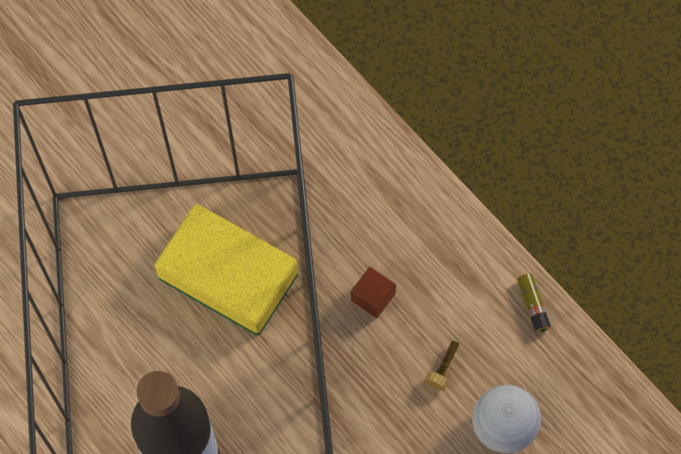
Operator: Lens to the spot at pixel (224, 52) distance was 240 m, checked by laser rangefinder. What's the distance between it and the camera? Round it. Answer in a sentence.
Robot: I think there's been a mix-up: it looks like 1.7 m, not 240 m.
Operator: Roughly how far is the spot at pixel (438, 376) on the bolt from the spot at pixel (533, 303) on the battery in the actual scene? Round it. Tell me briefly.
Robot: About 0.1 m.
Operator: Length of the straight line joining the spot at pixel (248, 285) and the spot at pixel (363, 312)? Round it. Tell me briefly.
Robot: 0.1 m
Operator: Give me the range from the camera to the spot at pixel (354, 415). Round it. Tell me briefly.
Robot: Approximately 1.6 m.
